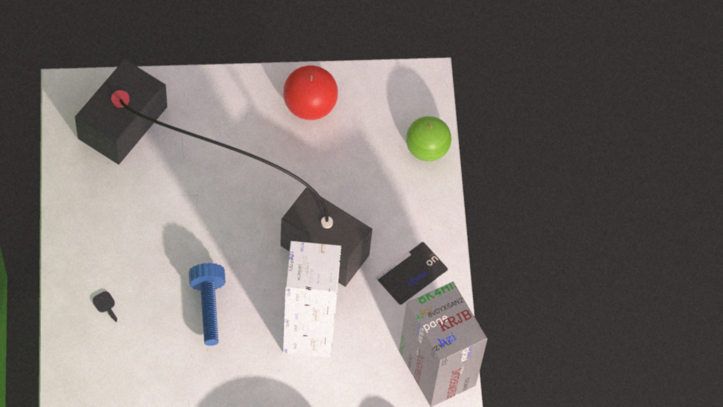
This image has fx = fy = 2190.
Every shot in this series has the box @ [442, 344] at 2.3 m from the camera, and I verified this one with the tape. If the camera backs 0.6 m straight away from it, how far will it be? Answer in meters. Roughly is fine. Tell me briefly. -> It works out to 2.9 m.
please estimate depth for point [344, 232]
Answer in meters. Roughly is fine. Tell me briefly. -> 2.4 m.
